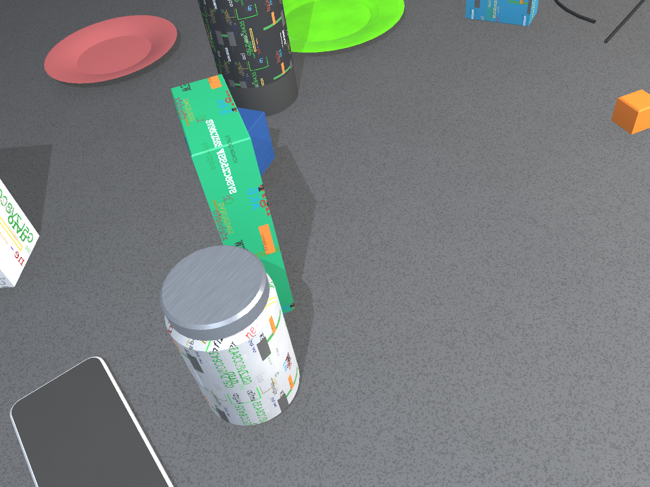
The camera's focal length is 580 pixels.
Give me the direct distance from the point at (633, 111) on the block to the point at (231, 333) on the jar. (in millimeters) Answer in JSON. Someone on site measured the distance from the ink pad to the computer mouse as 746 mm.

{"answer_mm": 457}

